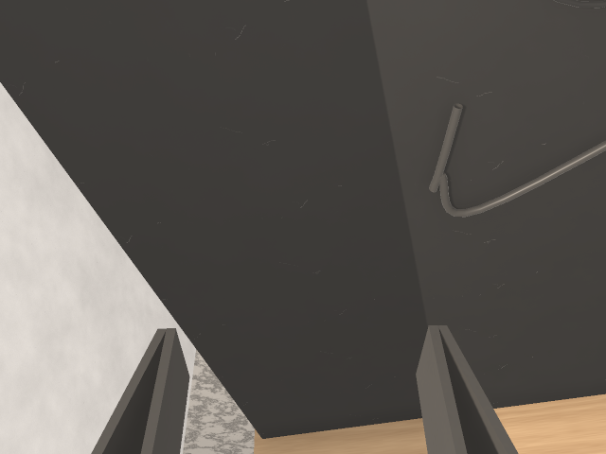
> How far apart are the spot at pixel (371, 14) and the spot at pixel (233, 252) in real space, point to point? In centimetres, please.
24.3 centimetres
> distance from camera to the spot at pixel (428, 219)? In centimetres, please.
48.8 centimetres
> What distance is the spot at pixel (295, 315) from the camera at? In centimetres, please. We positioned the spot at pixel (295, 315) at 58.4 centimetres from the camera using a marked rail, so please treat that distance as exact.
58.4 centimetres
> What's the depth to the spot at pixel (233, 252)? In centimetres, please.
51.3 centimetres
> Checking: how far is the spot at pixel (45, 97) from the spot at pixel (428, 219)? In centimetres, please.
30.9 centimetres
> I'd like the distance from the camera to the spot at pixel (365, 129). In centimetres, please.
41.9 centimetres
